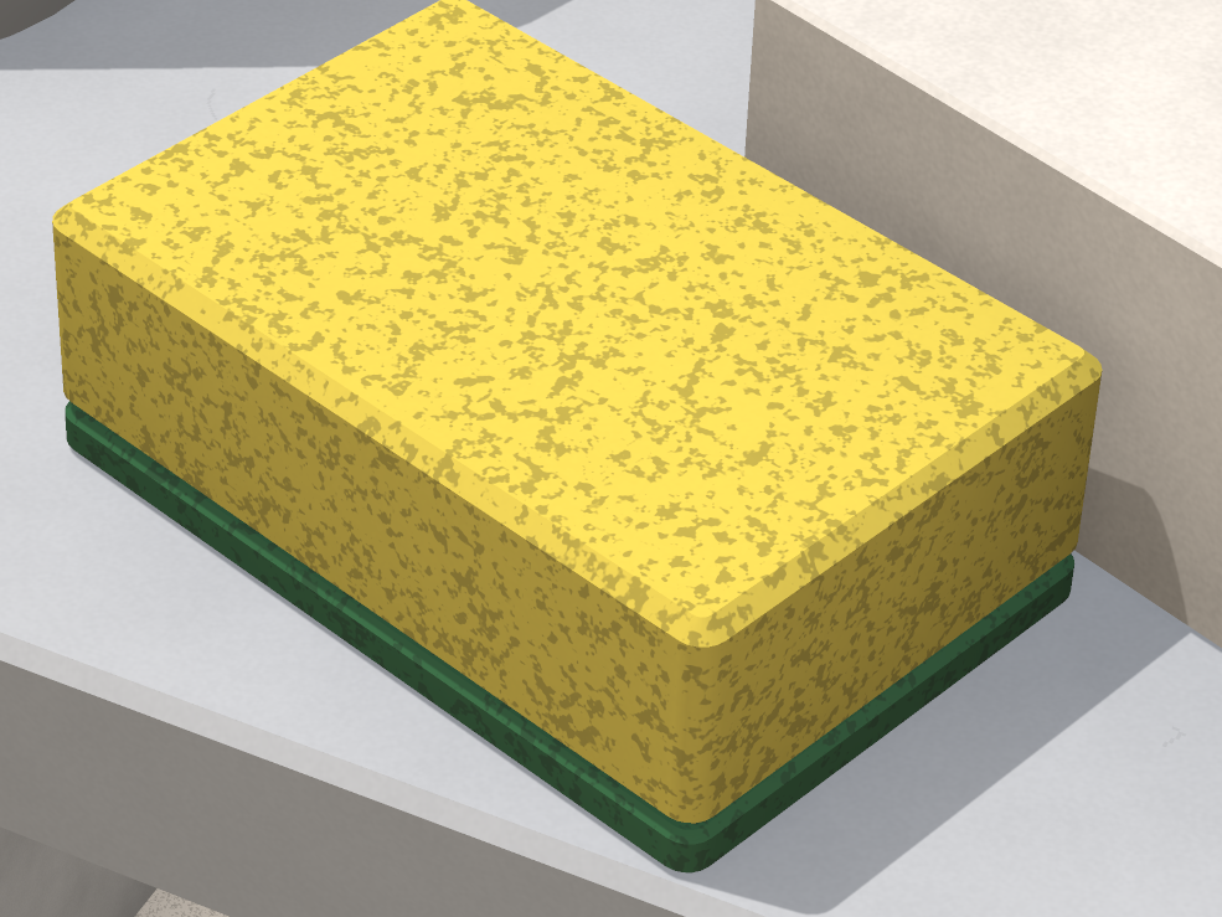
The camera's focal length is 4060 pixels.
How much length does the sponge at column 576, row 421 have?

10.2 centimeters

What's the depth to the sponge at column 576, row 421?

40.9 centimeters

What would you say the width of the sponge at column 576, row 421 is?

6.9 centimeters

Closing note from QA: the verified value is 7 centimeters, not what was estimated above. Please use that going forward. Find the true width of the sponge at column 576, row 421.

7 centimeters

